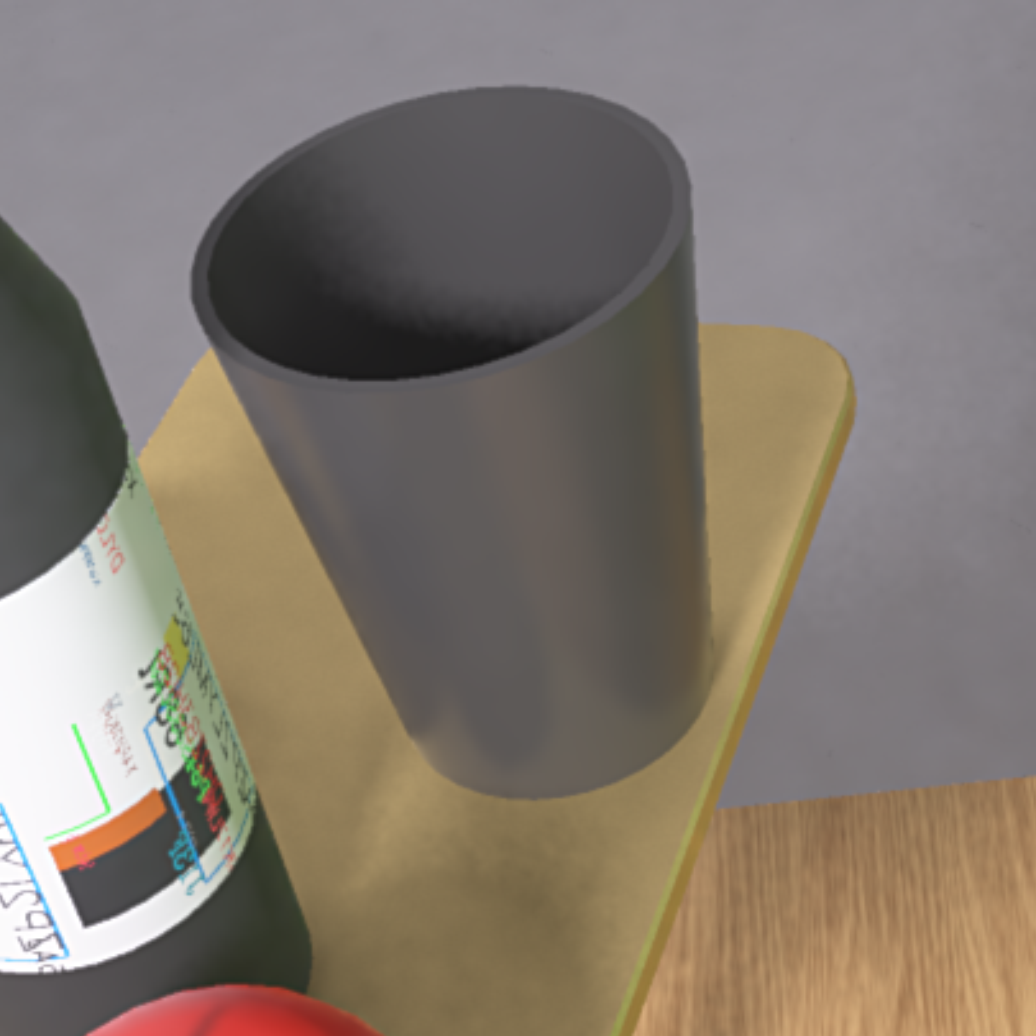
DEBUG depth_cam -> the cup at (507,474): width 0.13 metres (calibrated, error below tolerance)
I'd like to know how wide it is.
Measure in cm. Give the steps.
True size = 13.0 cm (as stated)
So the width is 13.0 cm.
